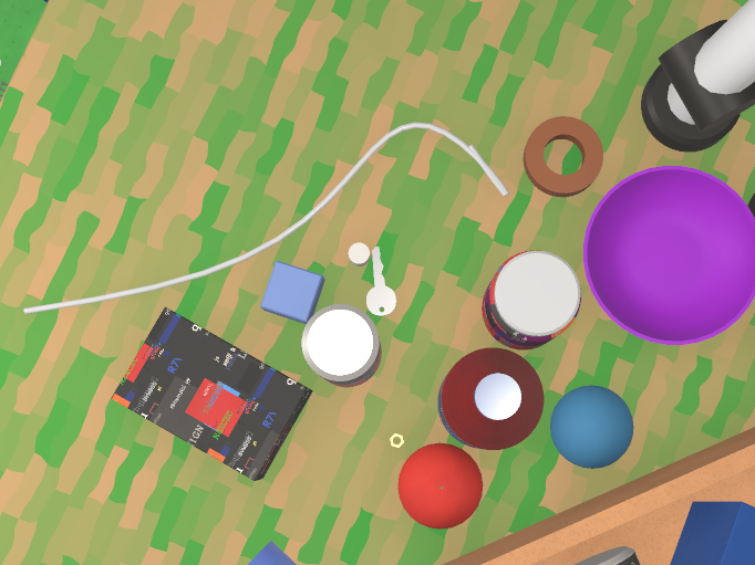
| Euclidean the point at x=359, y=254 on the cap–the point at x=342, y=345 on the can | 13.9 centimeters |
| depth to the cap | 114.5 centimeters |
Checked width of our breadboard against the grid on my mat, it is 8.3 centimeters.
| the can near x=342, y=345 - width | 5.7 centimeters |
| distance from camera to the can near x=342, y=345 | 102 centimeters |
